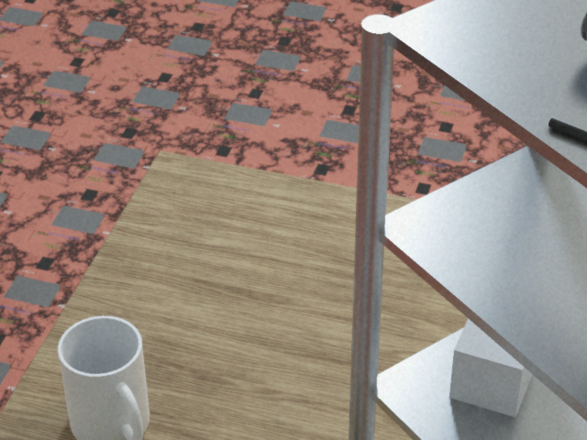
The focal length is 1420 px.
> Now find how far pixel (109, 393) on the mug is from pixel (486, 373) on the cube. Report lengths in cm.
~48.1 centimeters.
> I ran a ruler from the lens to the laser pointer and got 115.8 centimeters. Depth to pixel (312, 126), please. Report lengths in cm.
~298.1 centimeters.
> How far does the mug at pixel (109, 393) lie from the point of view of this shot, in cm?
~137.2 centimeters.
